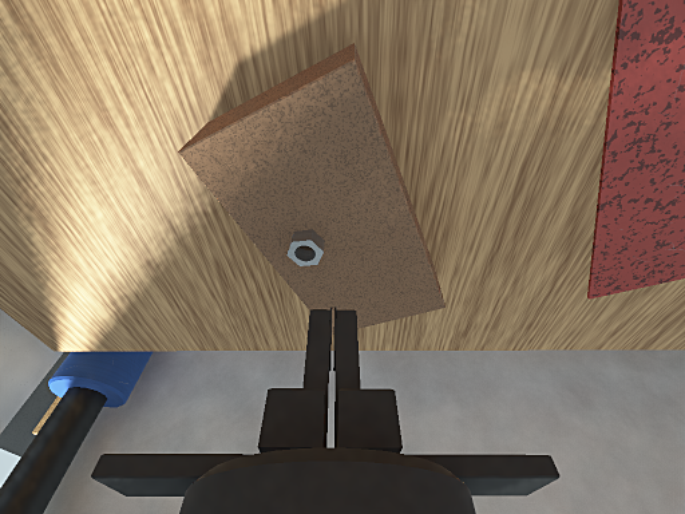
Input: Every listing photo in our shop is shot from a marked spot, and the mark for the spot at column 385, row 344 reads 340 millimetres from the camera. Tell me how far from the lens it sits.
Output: 340 millimetres
